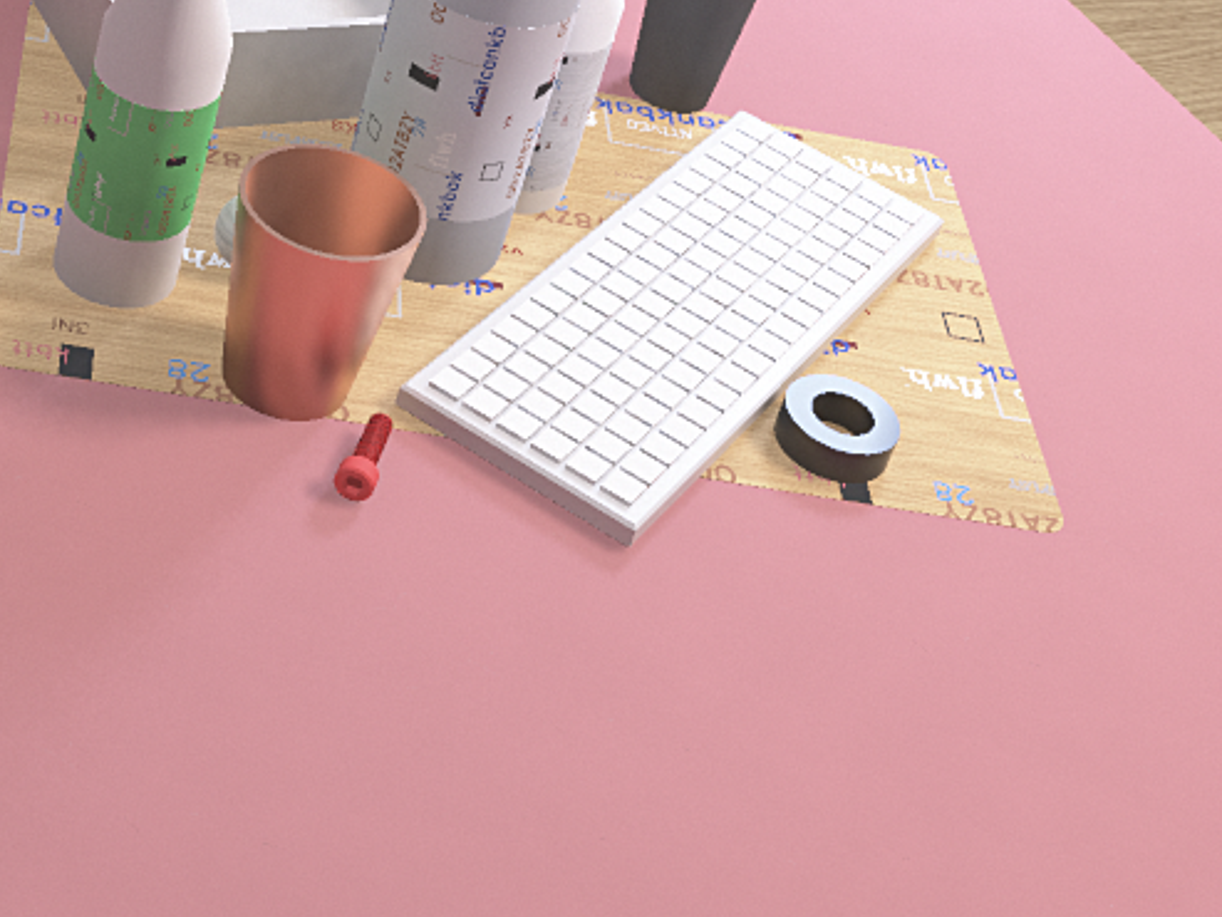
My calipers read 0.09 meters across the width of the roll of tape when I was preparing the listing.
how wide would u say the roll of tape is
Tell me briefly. 0.09 meters, going by the figure you gave.
